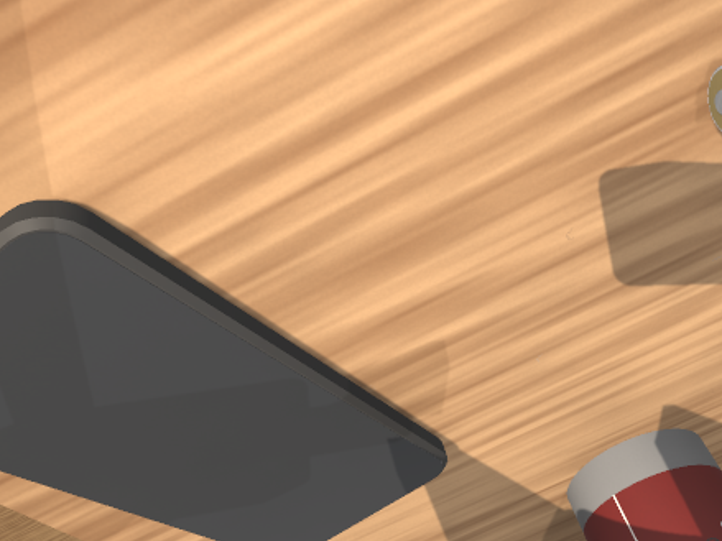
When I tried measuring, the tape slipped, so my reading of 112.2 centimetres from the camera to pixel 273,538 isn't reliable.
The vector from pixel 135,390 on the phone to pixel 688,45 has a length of 13.5 centimetres.
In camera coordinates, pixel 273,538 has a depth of 22 centimetres.
